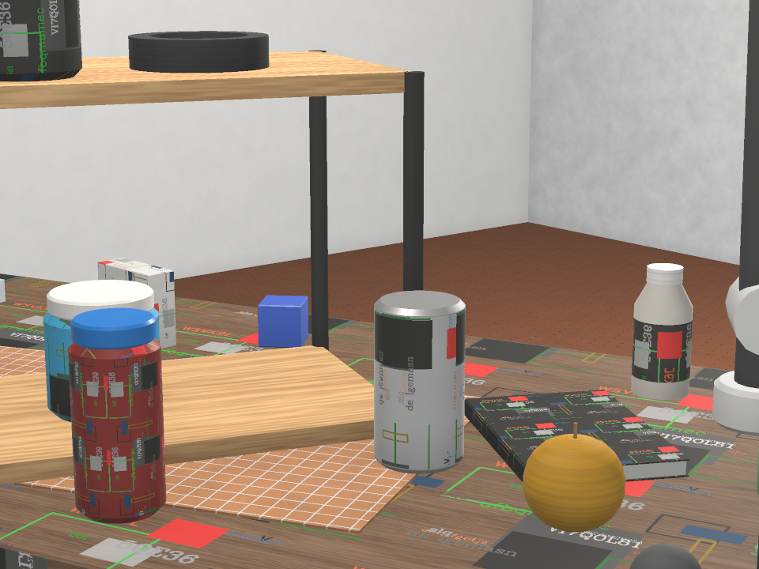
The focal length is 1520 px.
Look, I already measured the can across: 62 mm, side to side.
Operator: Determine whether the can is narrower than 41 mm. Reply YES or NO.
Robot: NO
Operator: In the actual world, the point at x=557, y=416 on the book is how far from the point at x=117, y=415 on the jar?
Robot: 353 mm
